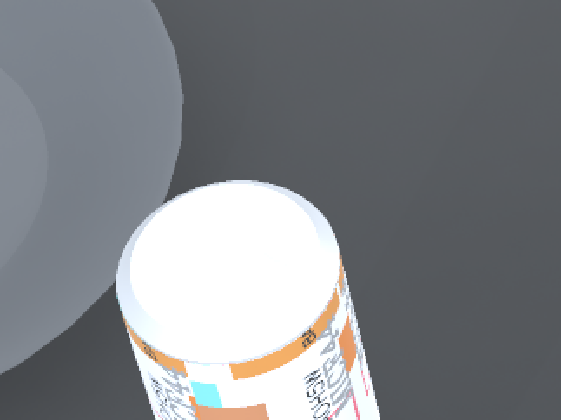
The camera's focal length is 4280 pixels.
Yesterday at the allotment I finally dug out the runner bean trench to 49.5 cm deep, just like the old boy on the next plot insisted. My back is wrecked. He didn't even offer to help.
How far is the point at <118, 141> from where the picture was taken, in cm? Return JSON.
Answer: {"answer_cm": 118.3}
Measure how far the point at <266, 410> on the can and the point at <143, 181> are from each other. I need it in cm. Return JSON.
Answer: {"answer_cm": 17.6}
